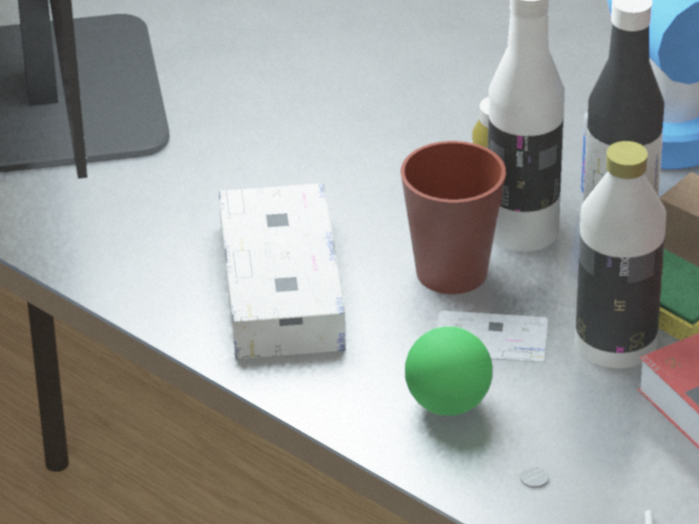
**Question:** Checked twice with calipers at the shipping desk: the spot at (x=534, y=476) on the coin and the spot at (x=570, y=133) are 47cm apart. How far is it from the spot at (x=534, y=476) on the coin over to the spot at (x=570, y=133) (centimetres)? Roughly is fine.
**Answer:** 47cm

